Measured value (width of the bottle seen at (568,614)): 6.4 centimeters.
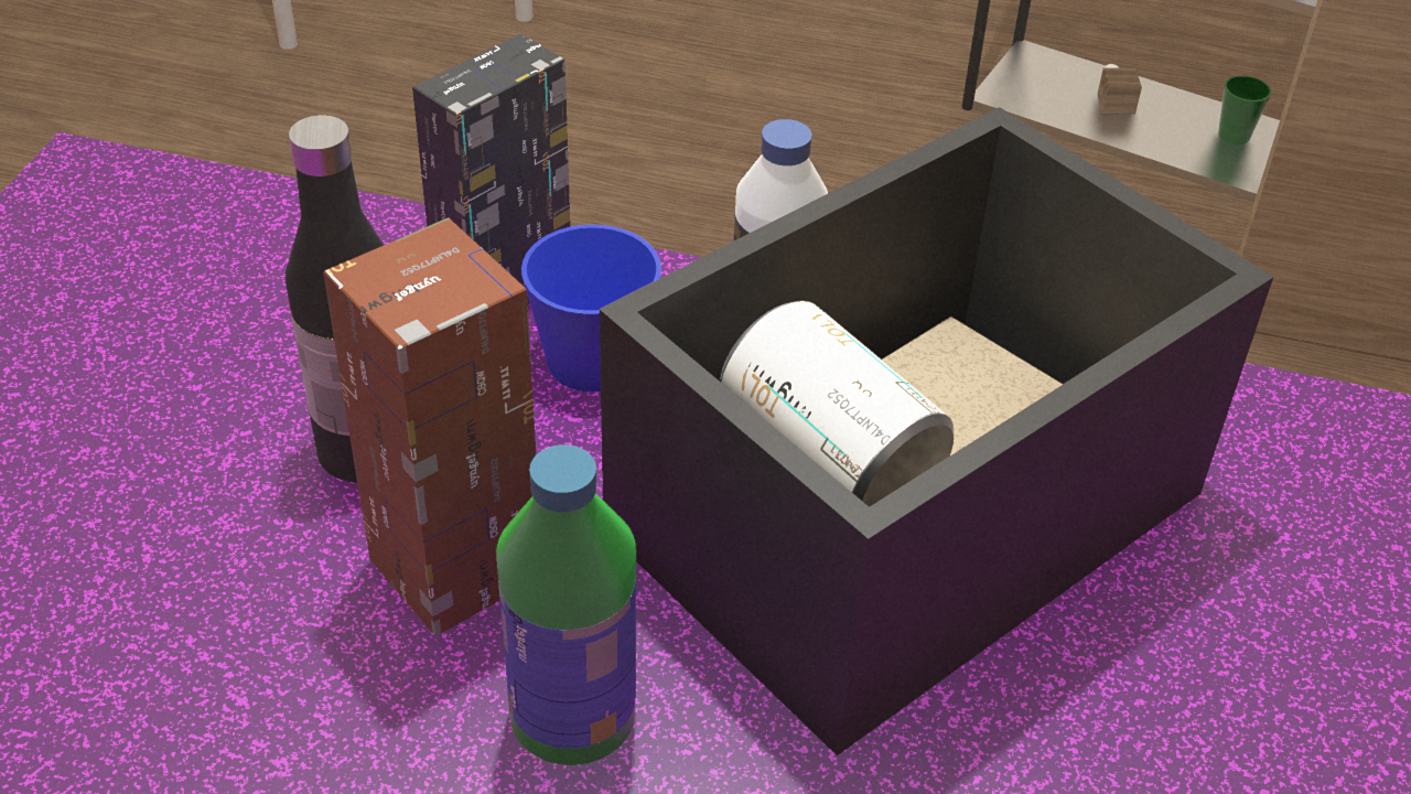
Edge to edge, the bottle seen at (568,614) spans 6.4 centimeters.
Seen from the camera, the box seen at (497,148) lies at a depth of 103.7 centimeters.
